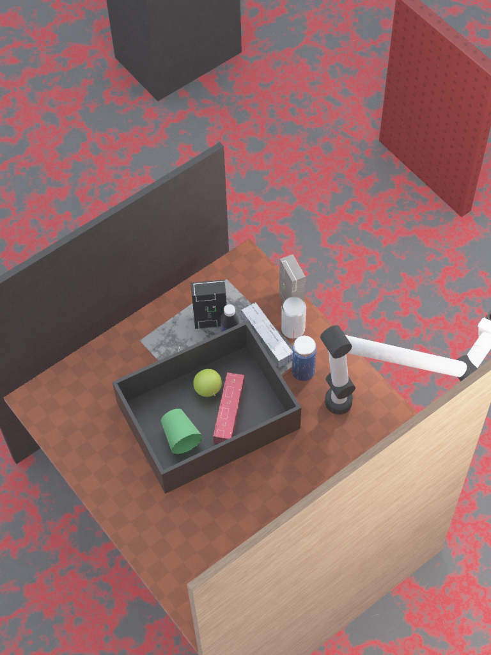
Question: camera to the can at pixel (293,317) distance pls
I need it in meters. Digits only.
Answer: 3.33

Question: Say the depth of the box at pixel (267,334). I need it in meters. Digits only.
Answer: 3.39

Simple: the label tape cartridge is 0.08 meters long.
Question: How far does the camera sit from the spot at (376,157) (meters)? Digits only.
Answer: 4.56

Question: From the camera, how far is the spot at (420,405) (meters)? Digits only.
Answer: 4.03

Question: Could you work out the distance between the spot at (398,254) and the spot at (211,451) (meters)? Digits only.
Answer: 1.47

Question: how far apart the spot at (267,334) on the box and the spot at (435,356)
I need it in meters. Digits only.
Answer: 0.48

